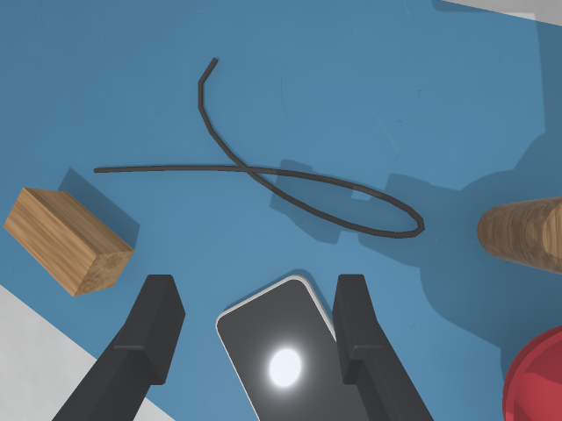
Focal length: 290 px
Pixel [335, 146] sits 19.1 cm from the camera.
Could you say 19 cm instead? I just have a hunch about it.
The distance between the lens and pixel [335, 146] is 19.1 cm.
